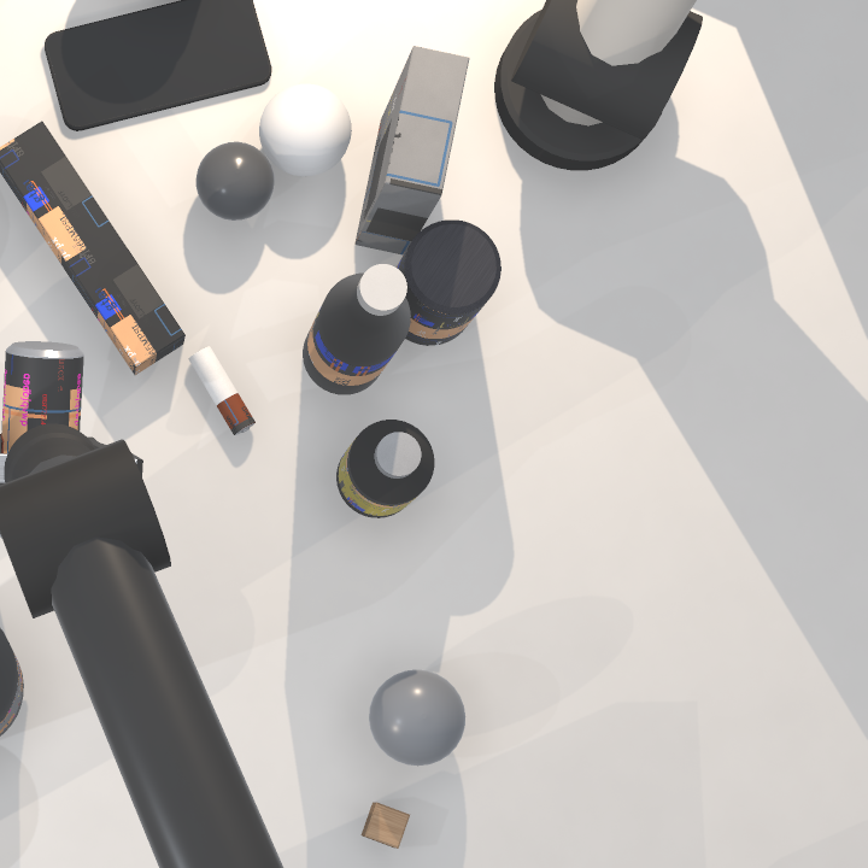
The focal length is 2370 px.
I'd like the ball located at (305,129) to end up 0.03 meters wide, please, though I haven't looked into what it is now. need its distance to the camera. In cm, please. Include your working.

Physical size ≈ 6.5 cm
Opposite edges: (259, 129), (351, 129)
Size in the image = 351 − 259 = 92 px
Depth = focal length × physical size / size in the image = 2370 × 6.5 / 92 = 167.4 cm
